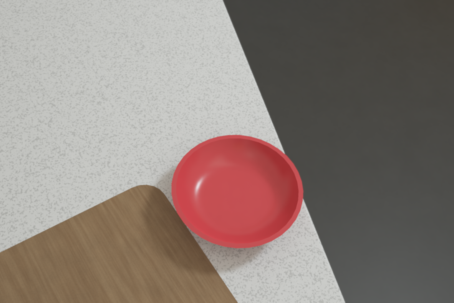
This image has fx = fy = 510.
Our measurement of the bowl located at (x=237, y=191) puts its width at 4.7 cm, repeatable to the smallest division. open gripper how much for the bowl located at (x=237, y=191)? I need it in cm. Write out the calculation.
Actual size ≈ 4.7 cm (as stated)
Answer: 4.7 cm
